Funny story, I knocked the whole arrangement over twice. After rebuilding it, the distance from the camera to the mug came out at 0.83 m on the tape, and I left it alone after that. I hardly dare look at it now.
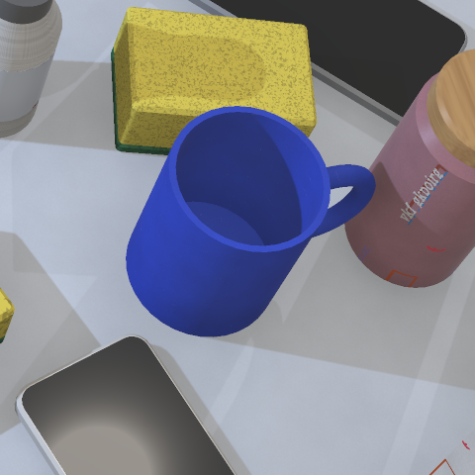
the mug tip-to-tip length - 0.109 m
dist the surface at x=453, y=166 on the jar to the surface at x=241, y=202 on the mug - 0.117 m
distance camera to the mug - 0.83 m
